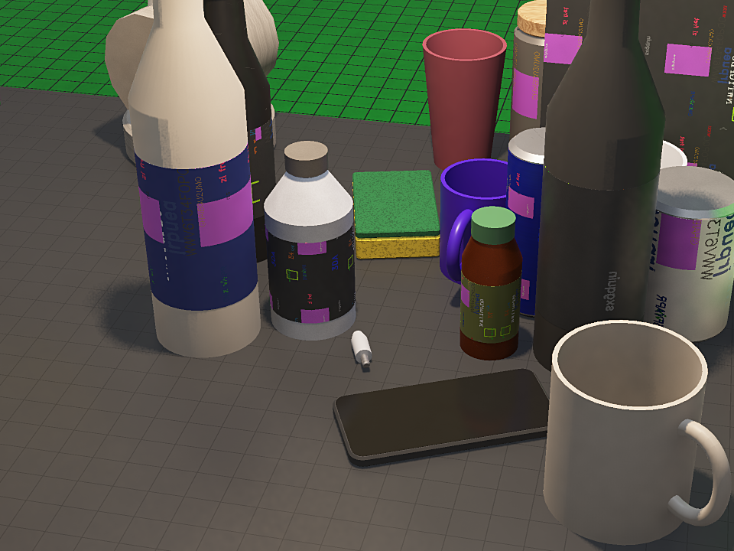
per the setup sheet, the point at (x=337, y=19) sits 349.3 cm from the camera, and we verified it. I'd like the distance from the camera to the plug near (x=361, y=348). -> roughly 94.4 cm
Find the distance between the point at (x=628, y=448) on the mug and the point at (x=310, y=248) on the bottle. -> roughly 28.6 cm
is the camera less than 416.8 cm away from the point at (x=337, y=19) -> yep
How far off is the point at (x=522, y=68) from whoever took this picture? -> roughly 113.4 cm
